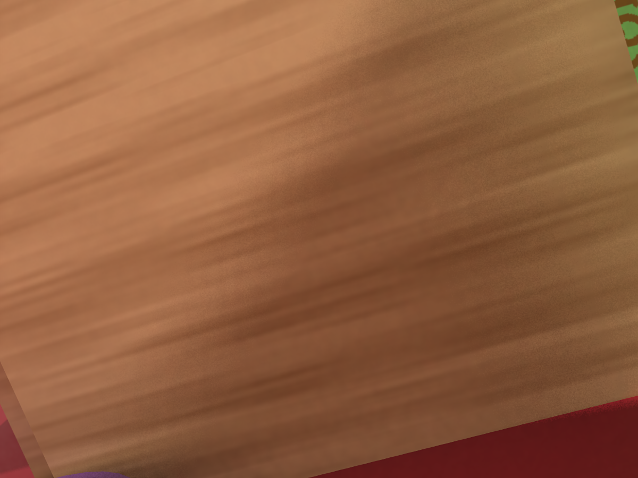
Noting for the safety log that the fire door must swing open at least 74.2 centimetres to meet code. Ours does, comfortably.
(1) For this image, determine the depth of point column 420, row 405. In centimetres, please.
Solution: 23.6 centimetres
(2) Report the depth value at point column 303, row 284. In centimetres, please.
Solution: 23.3 centimetres
